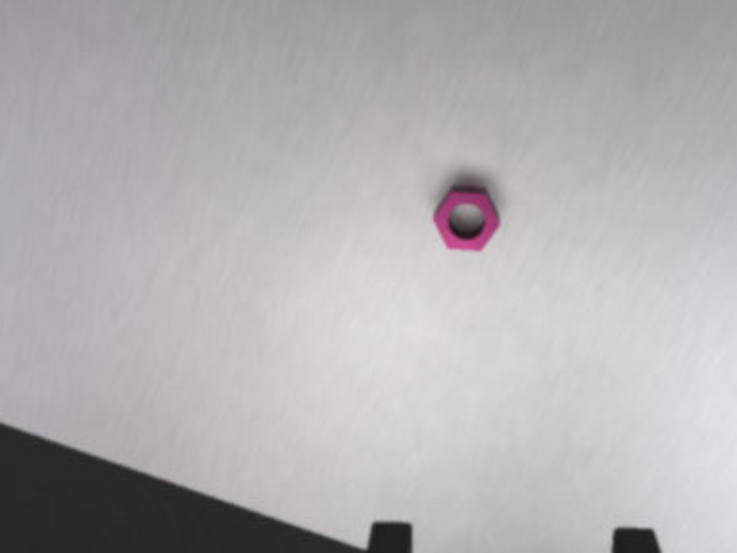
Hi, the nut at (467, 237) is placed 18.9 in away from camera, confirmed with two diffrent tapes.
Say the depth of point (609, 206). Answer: 18.7 in.
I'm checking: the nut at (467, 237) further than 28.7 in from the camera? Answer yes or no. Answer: No
